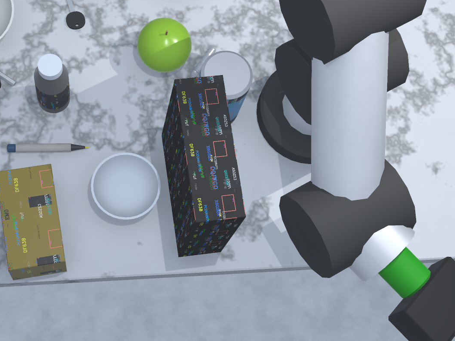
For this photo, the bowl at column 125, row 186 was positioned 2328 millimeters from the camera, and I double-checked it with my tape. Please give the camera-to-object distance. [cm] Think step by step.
Depth = 232.8 cm, as given
There's nothing to calculate: the depth is 232.8 cm.
